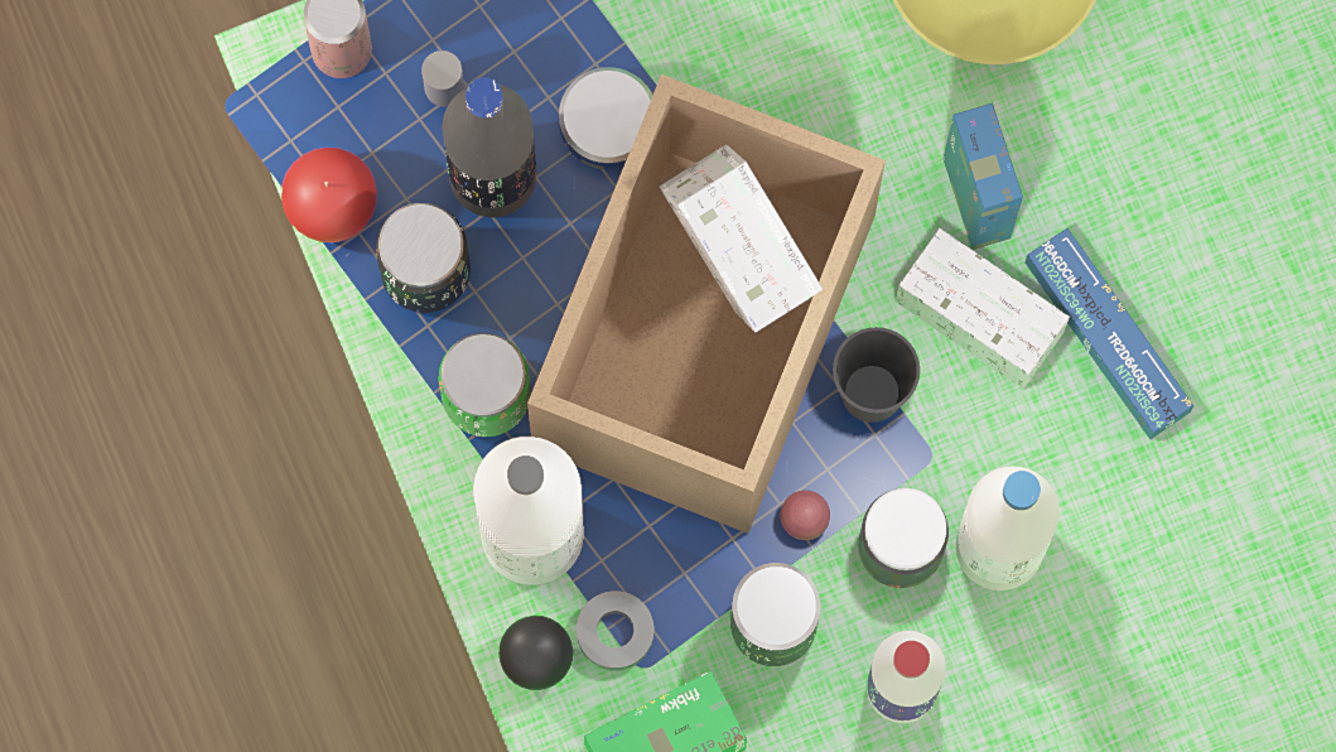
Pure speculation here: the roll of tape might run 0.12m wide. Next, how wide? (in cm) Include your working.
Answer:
Distance from the camera ~ 504.2 cm
Opposite edges: (577, 630), (652, 630)
Size in pixels = 652 - 577 = 75 px
Focal length ~ 5910 px
Real size = distance from the camera * size in pixels / focal length = 504.2 * 75 / 5910 = 6.4 cm
